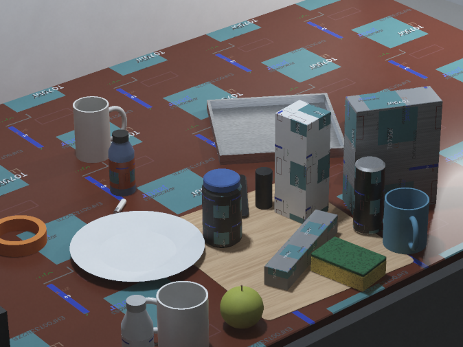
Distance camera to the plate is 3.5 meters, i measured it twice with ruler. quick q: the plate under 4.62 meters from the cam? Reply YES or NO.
YES.
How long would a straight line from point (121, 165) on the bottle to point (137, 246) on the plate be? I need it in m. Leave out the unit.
0.24
